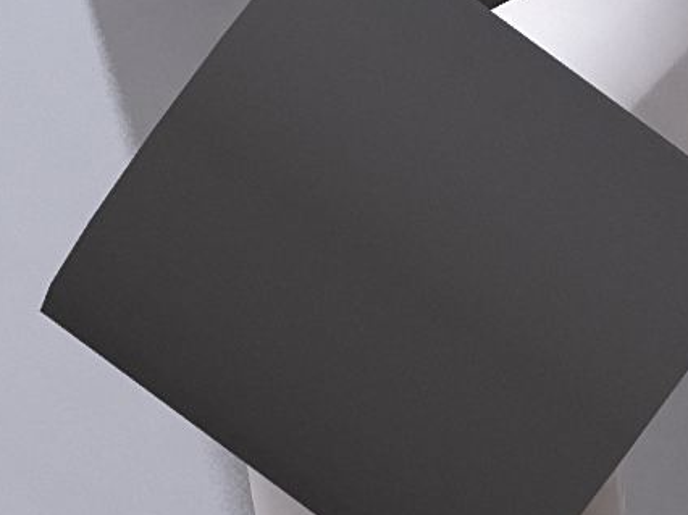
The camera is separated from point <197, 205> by 73.9 cm.
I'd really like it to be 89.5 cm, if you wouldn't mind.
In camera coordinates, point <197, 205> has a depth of 73.9 cm.
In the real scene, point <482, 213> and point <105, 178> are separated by 68.1 cm, point to point.
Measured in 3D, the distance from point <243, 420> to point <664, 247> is 5.6 cm.
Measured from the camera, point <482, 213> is 73.8 cm away.
